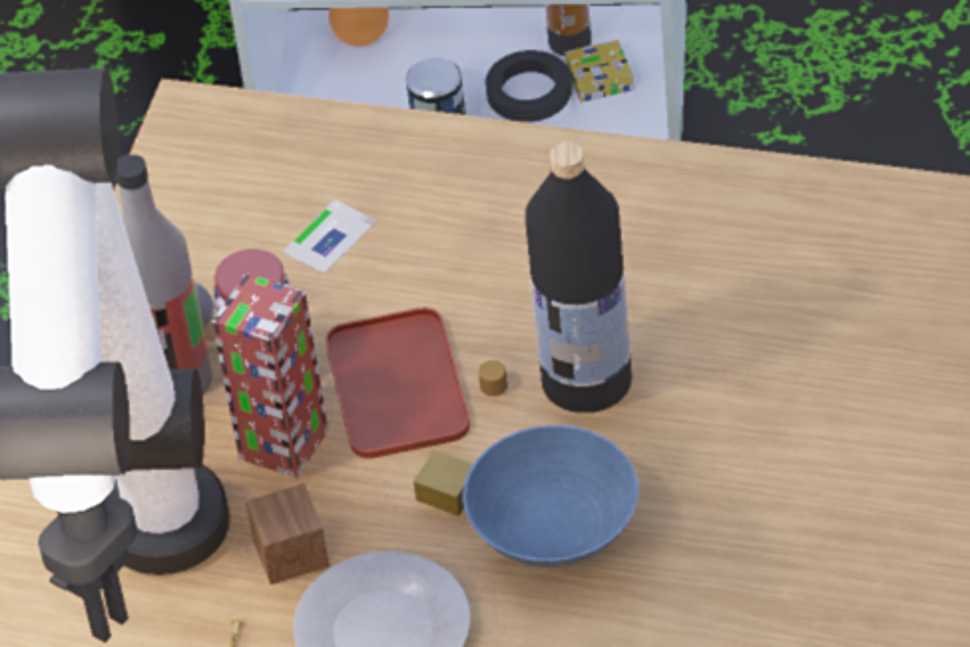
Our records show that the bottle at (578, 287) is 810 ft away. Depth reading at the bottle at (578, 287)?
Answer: I think there's been a mix-up: it looks like 11.5 ft, not 810 ft.
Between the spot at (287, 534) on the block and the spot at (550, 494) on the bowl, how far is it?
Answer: They're about 0.8 ft apart.
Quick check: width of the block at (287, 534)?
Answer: Approximately 0.2 ft.
